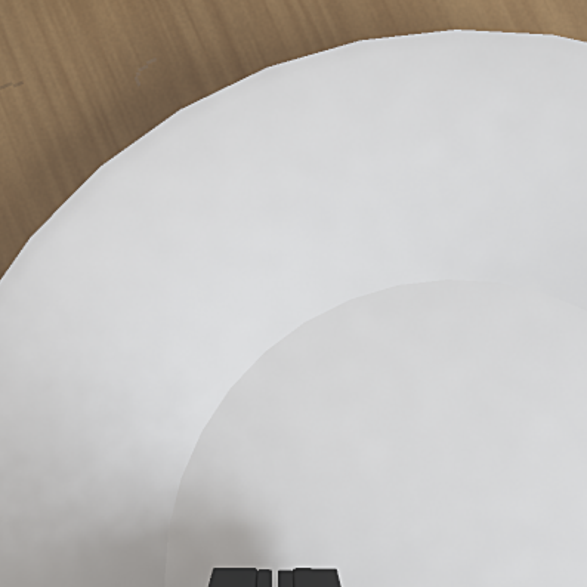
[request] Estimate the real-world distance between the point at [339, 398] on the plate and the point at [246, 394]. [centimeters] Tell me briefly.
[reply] Somewhere around 1.7 centimeters.
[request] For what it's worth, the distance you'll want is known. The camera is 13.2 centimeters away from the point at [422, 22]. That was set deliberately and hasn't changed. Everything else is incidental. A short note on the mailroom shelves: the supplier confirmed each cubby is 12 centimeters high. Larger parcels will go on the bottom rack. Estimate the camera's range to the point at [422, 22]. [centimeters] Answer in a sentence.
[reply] The camera is 13.2 centimeters from the point at [422, 22].
